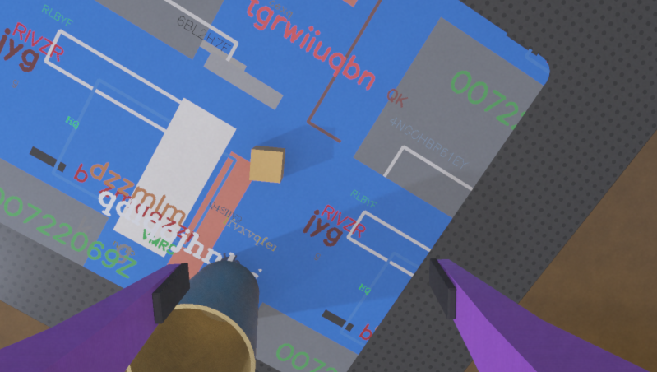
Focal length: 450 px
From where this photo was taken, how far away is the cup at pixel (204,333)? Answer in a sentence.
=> The cup at pixel (204,333) sits about 388 mm away.
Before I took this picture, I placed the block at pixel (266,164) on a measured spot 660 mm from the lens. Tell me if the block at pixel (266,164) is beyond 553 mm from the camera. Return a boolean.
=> true
